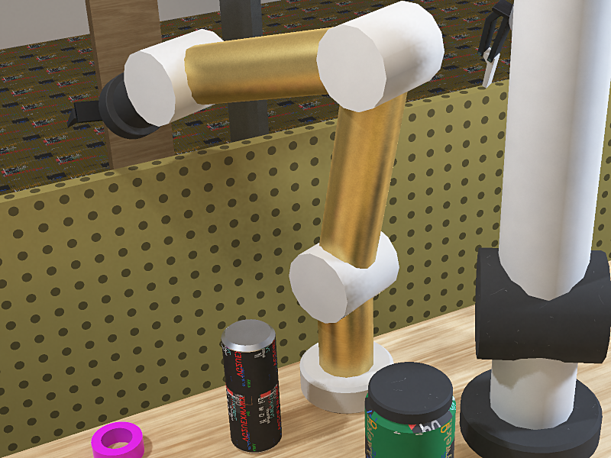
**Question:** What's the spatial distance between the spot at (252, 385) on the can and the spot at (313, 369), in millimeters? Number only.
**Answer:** 124

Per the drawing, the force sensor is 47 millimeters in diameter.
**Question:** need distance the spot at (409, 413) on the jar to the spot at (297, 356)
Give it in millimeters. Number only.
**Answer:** 612

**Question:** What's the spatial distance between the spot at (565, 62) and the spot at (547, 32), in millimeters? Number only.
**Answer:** 29

